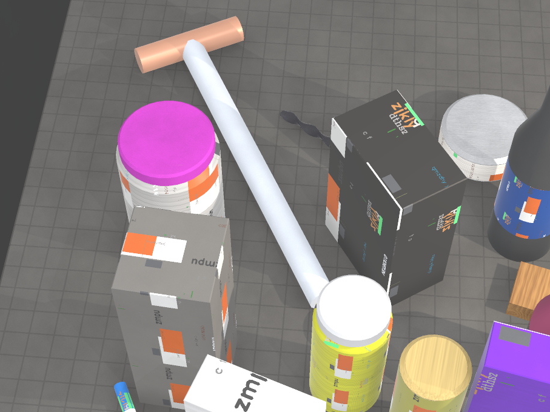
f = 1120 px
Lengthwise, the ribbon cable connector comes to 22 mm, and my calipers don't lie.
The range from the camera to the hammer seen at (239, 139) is 1068 mm.
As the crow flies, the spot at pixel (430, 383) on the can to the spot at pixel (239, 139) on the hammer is 353 mm.
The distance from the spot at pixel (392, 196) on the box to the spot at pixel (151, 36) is 415 mm.
